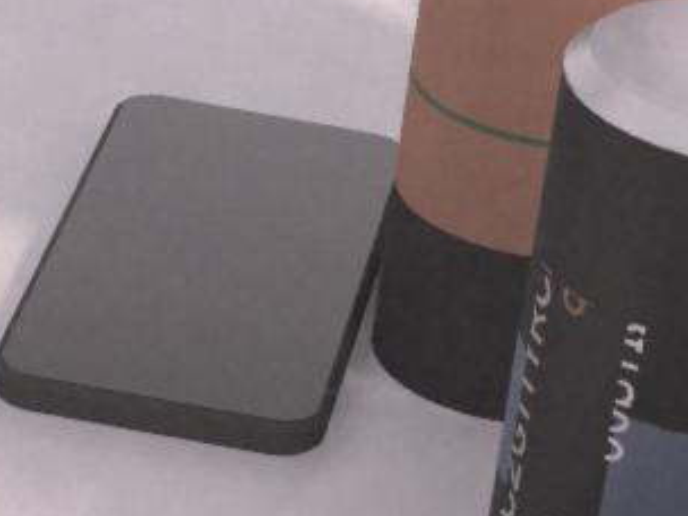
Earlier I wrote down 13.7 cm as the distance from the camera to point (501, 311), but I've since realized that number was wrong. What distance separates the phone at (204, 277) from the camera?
Approx. 86.4 cm.

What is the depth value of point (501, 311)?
Approx. 82.8 cm.

